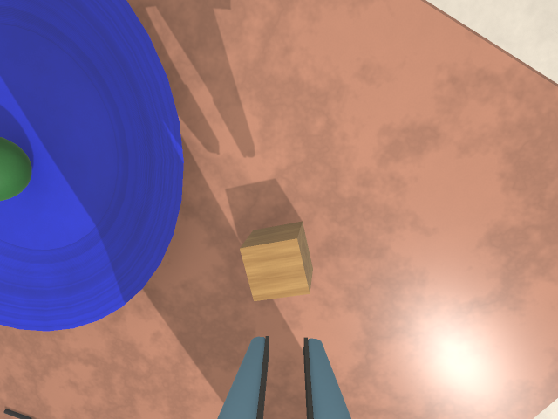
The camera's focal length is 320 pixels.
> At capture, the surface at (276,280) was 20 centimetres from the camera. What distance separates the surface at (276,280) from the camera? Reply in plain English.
The distance from the camera to the surface at (276,280) is 20 centimetres.
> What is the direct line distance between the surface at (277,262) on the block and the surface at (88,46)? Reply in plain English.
Taking depth into account, the surface at (277,262) on the block and the surface at (88,46) are 18.7 centimetres apart.
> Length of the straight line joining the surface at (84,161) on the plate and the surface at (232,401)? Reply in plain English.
The straight-line distance between the surface at (84,161) on the plate and the surface at (232,401) is 20.8 centimetres.
